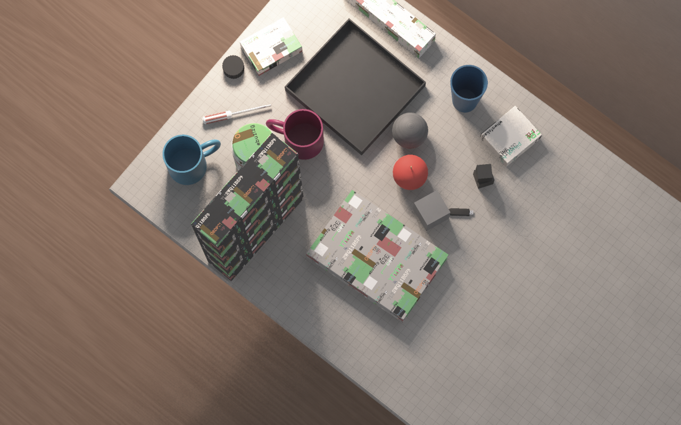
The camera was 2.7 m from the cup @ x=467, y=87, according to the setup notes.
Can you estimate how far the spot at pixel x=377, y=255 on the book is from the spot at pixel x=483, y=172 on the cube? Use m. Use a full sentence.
Between the spot at pixel x=483, y=172 on the cube and the spot at pixel x=377, y=255 on the book, the distance is 0.2 m.
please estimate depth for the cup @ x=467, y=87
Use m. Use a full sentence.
The cup @ x=467, y=87 sits 2.7 m from the camera.
